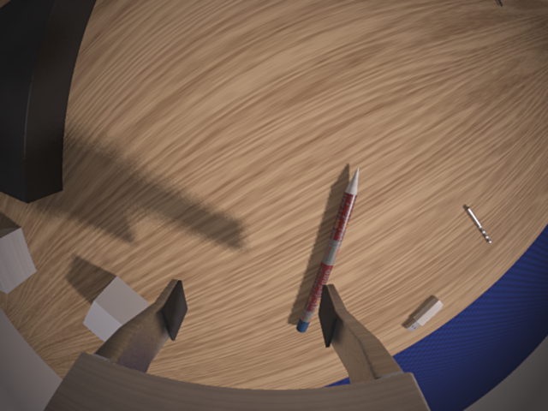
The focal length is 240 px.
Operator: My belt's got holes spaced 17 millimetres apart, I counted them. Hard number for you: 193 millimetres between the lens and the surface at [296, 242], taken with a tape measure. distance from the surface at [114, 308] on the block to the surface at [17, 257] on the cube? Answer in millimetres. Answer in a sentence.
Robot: Between the surface at [114, 308] on the block and the surface at [17, 257] on the cube, the distance is 191 millimetres.
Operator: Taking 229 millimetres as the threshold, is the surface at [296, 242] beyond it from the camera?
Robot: no
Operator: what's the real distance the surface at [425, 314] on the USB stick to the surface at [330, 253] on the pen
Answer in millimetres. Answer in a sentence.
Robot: Taking depth into account, the surface at [425, 314] on the USB stick and the surface at [330, 253] on the pen are 159 millimetres apart.
